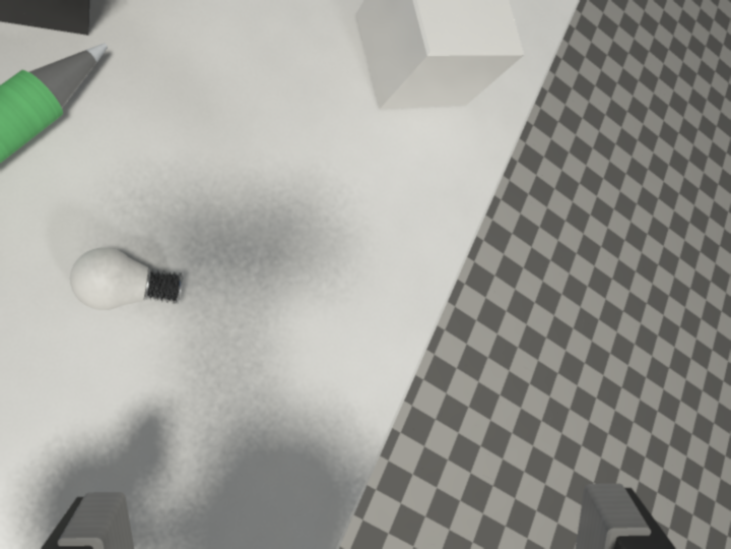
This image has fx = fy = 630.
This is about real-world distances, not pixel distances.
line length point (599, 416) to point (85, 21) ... 43.8 inches
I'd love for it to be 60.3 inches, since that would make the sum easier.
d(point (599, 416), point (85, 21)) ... 43.8 inches
